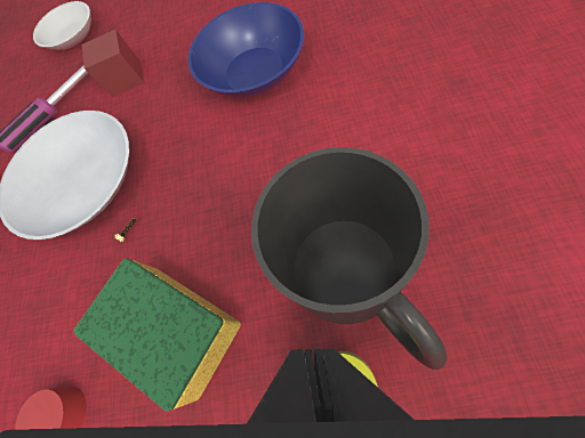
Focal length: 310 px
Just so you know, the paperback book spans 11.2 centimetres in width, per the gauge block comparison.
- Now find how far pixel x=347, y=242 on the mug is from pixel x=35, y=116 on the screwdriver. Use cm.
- about 36 centimetres
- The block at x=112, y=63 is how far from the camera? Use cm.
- about 31.5 centimetres
